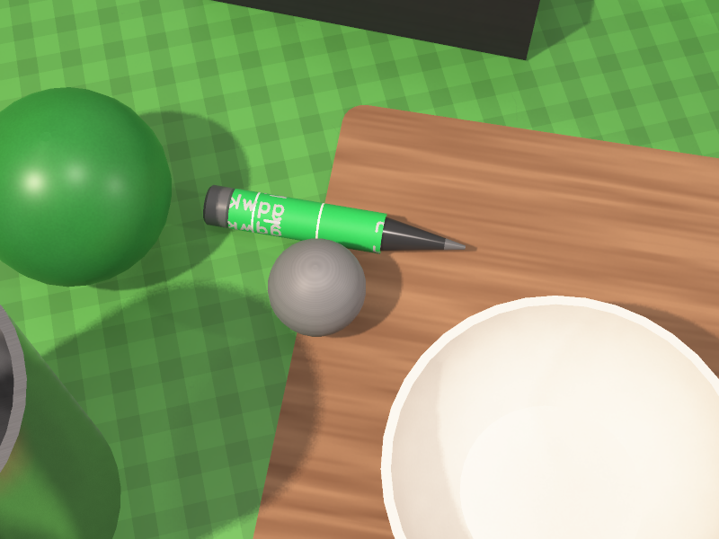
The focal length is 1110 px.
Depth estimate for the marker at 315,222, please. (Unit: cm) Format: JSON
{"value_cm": 38.9}

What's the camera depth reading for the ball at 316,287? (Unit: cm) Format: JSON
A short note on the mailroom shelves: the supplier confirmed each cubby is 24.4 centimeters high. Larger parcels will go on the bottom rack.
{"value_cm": 36}

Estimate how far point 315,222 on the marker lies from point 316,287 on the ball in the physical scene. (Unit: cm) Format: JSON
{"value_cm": 3.7}

